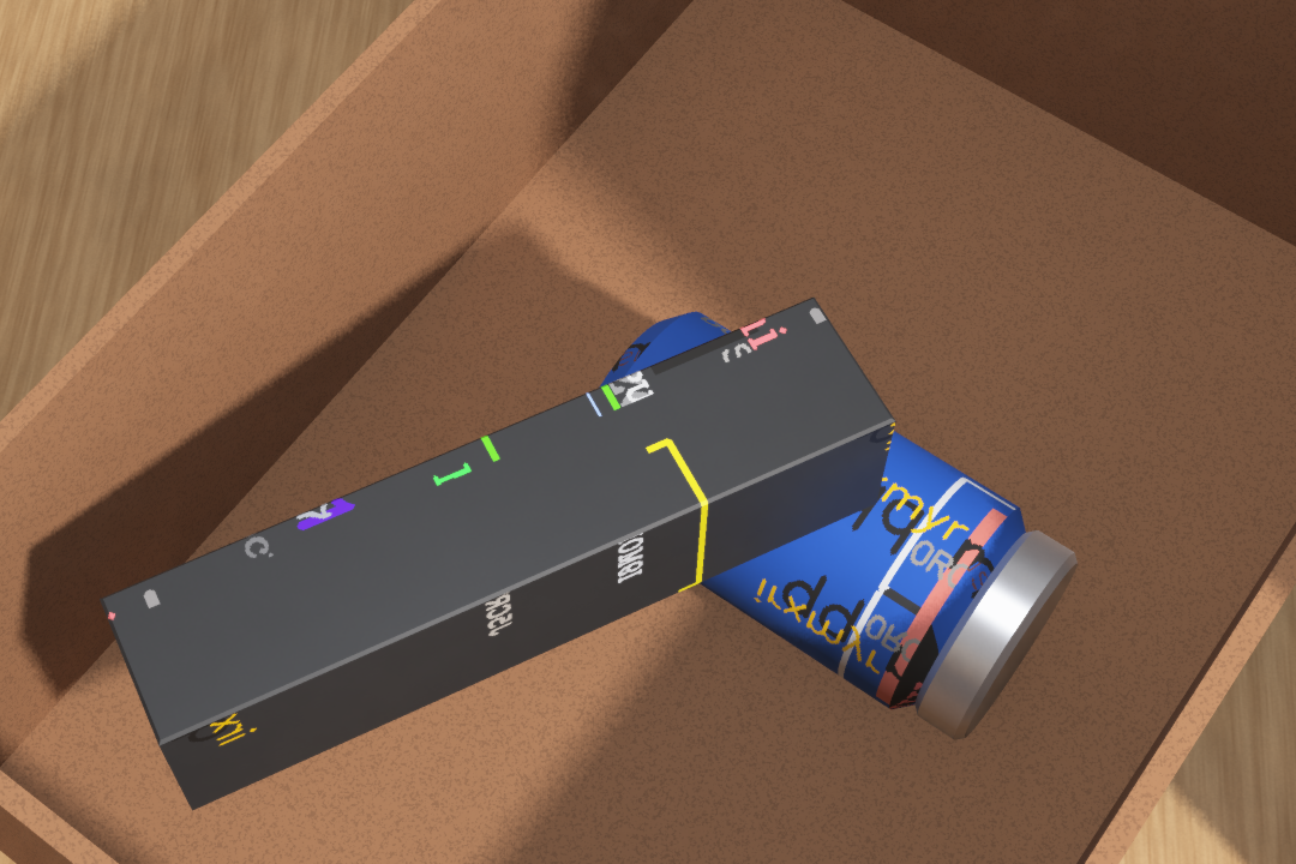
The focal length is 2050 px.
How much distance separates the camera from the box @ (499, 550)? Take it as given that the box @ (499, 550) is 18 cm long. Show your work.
Actual size = 18.0 cm (given)
Opposite edges: (143, 706), (875, 392)
Apparent size = √((875 - 143)² + (706 - 392)²) = 797 px
Distance = focal length · actual size / apparent size = 2050 · 18.0 / 797 = 46.3 cm
